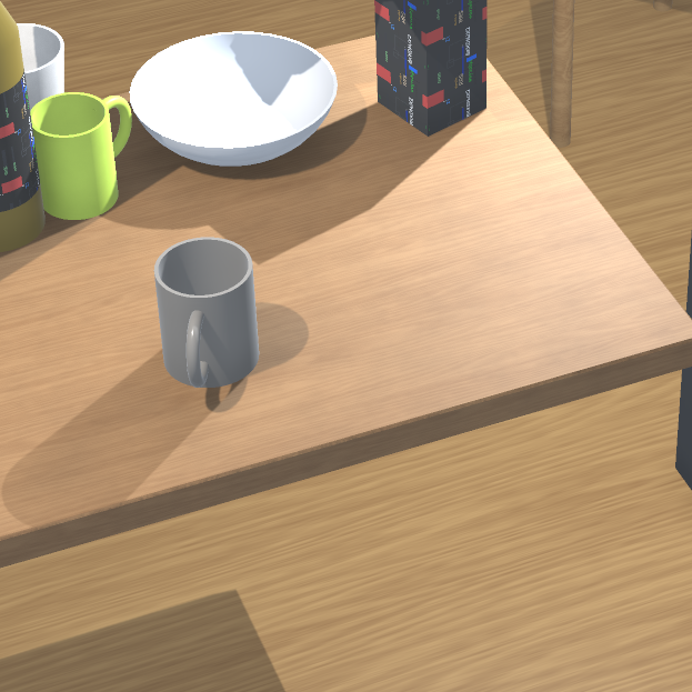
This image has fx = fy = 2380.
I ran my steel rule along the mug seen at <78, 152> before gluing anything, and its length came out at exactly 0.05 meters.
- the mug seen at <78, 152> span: 0.05 meters
